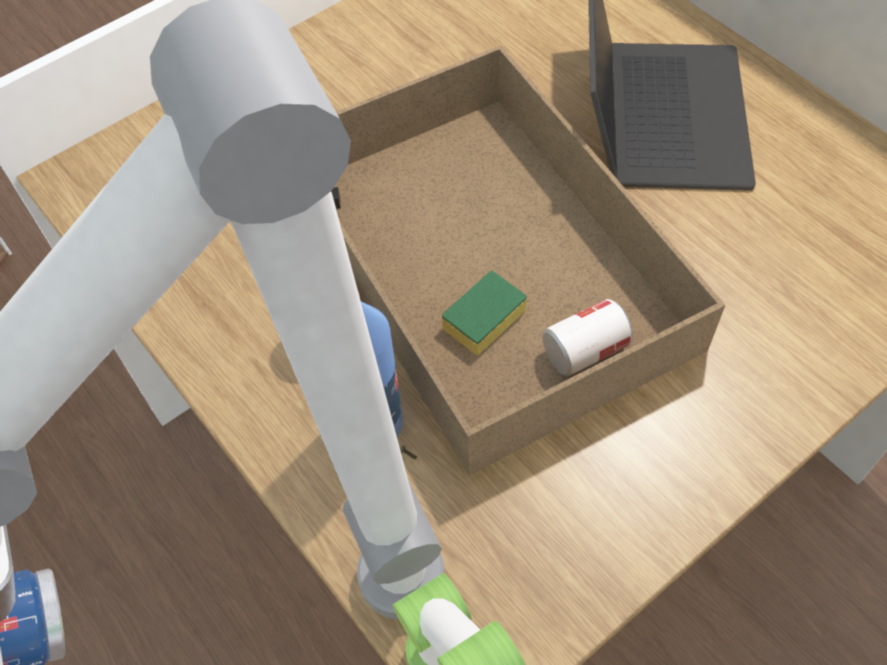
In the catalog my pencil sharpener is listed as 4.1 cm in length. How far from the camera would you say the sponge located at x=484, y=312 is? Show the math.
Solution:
Real size ≈ 11.7 cm
Edges: (456, 338), (512, 285)
Apparent size = √((512 - 456)² + (338 - 285)²) = 77 px
Focal length ≈ 960 px
Distance = focal length × real size / apparent size = 960 × 11.7 / 77 = 145.9 cm
